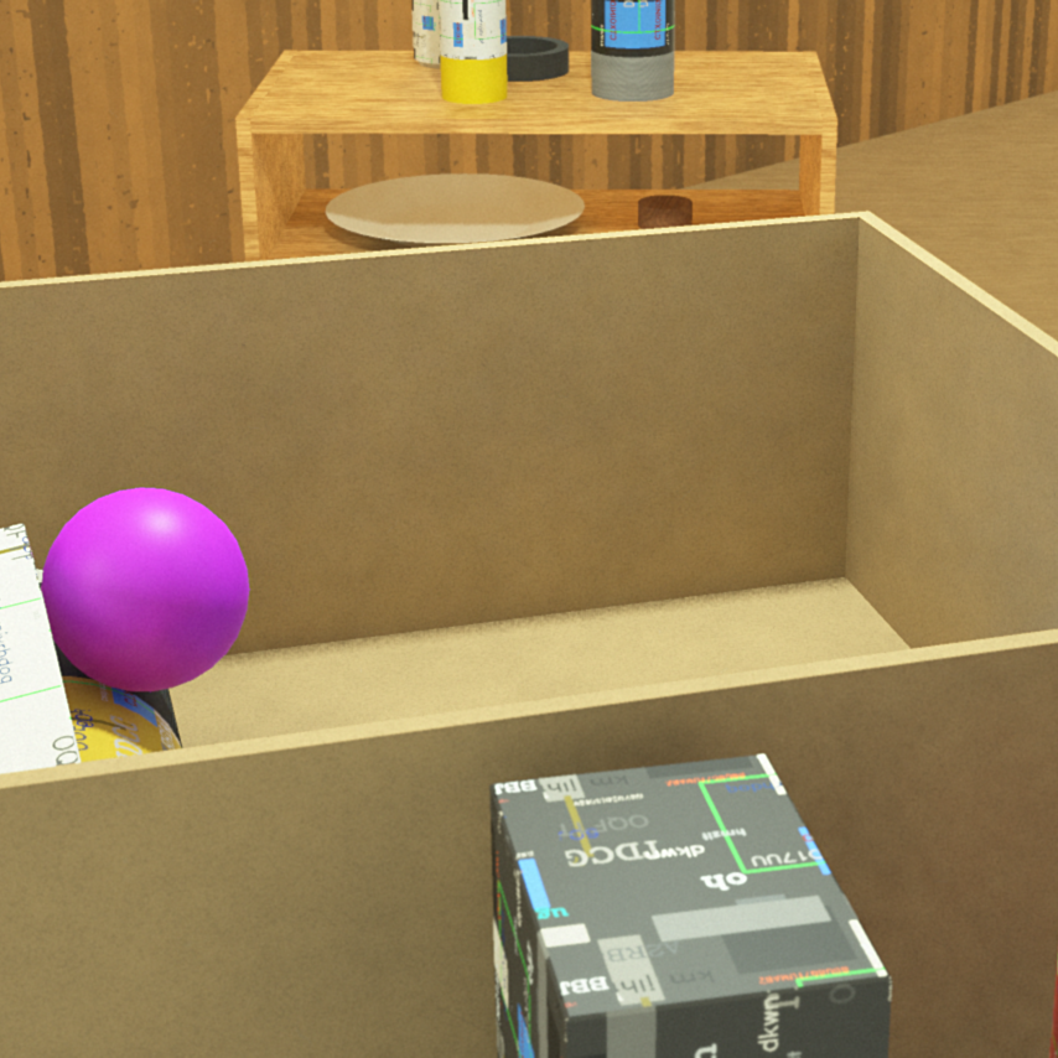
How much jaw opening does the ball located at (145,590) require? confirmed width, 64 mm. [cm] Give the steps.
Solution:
True size ≈ 6.4 cm (as stated)
There's nothing to calculate: the width is 6.4 cm.
